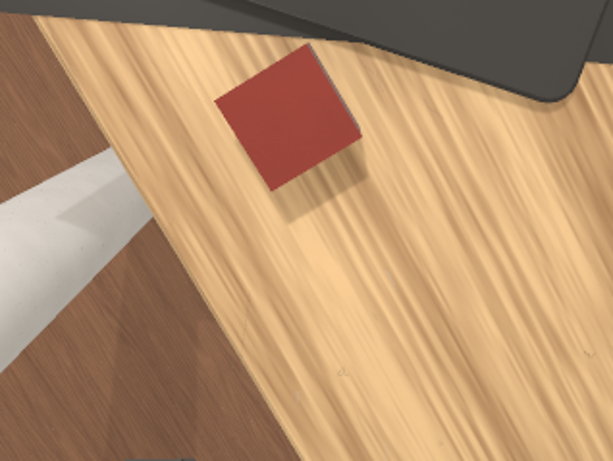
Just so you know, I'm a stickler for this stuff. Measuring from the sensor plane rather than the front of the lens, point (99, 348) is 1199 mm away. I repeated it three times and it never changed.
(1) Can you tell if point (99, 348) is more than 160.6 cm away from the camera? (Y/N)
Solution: N
